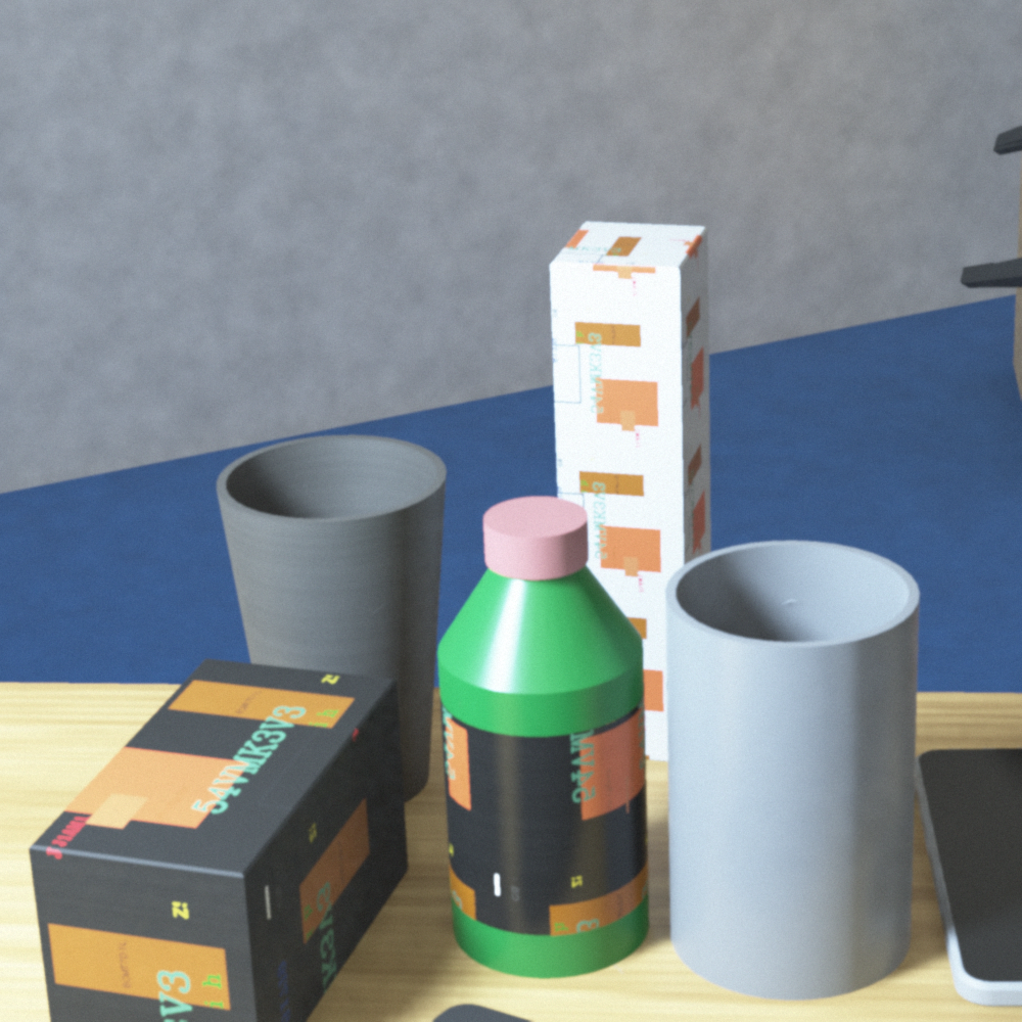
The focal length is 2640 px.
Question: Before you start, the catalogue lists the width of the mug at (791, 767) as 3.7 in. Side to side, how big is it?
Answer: 3.7 in

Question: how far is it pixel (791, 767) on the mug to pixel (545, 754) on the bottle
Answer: 3.7 in

